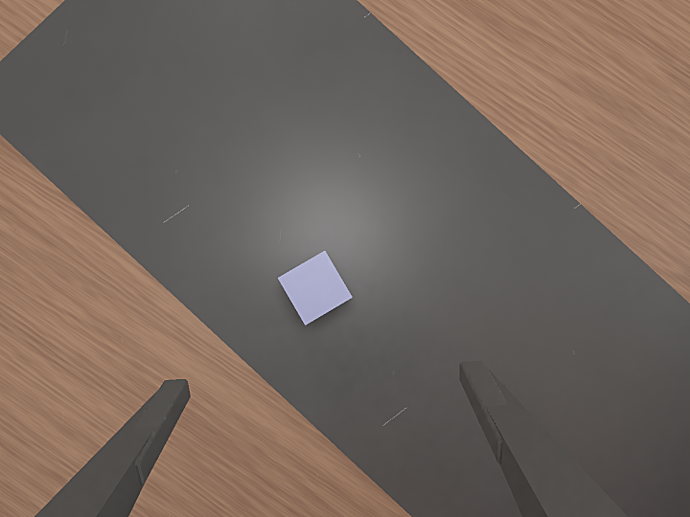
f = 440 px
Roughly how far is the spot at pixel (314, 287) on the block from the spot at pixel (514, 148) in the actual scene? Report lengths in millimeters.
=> 195
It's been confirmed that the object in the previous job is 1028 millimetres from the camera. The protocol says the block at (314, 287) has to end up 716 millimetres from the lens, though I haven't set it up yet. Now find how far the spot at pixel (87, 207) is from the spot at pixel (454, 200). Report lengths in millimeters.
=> 280
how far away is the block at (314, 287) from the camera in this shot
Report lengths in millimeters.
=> 300
